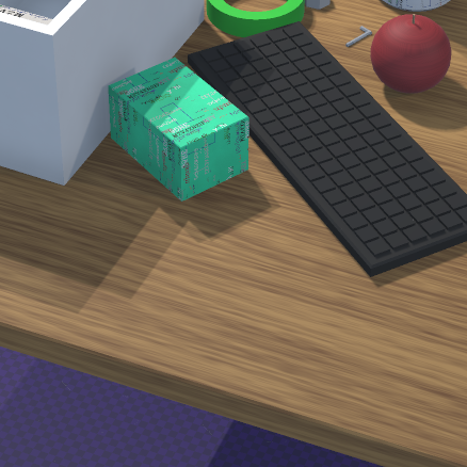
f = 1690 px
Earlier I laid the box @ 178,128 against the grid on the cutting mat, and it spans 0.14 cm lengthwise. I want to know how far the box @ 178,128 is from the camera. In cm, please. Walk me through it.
0.14 cm can't be right, so I'll go by the picture.
Physical span ≈ 13.9 cm
Opposite edges: (125, 78), (234, 176)
Apparent span = √((234 - 125)² + (176 - 78)²) = 147 px
Depth = focal length × physical span / apparent span = 1690 × 13.9 / 147 = 159.8 cm
